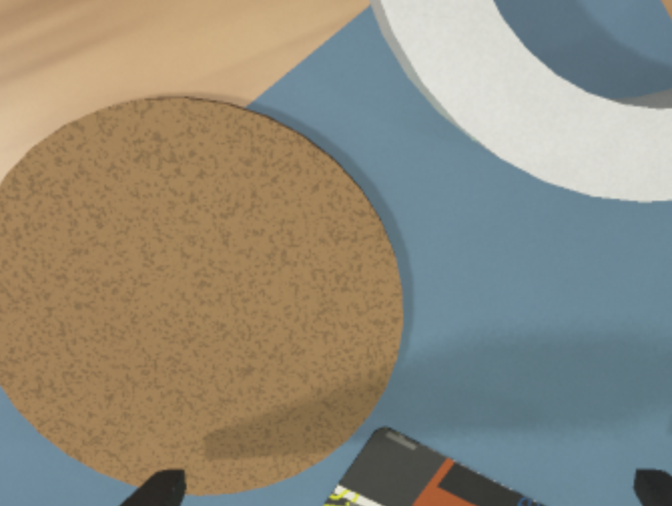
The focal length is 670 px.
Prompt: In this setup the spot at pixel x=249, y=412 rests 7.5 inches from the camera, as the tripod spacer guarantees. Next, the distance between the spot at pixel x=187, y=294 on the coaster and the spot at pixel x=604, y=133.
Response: About 4.4 inches

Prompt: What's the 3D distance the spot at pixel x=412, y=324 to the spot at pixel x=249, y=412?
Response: About 2.1 inches

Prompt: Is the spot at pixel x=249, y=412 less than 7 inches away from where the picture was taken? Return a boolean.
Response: False

